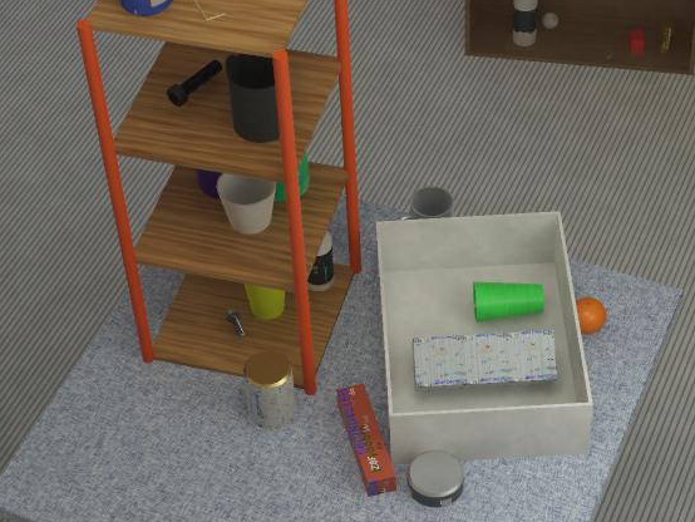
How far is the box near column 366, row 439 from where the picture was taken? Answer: 268 centimetres
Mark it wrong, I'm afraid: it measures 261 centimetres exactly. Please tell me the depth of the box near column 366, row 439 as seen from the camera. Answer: 261 centimetres
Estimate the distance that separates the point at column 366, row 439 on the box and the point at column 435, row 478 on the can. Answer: 12 centimetres
